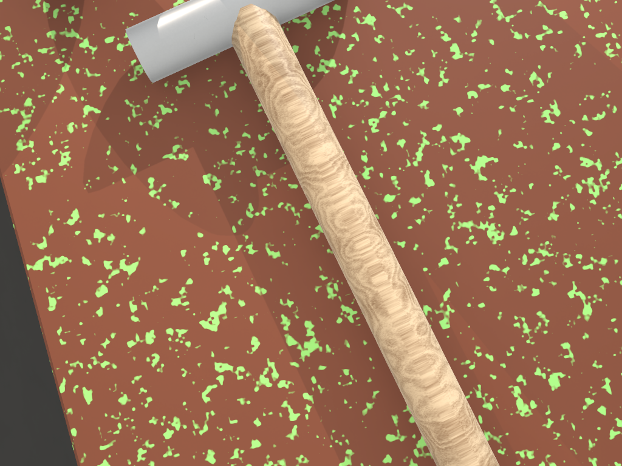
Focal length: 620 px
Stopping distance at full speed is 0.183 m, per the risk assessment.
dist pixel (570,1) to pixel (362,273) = 0.177 m
